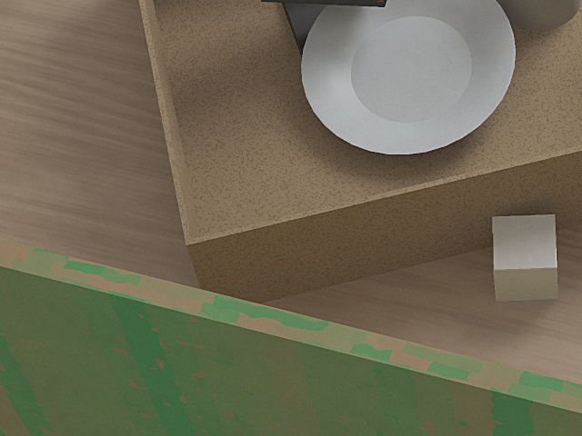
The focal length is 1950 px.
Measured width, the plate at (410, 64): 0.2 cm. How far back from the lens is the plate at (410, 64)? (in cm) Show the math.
0.2 cm can't be right, so I'll go by the picture.
True span: about 20.1 cm
Endpoints: (315, 112), (505, 14)
Span in pixels = sqrt((505 - 315)^2 + (112 - 14)^2) = 214 px
Distance = focal length * true span / span in pixels = 1950 * 20.1 / 214 = 183.2 cm
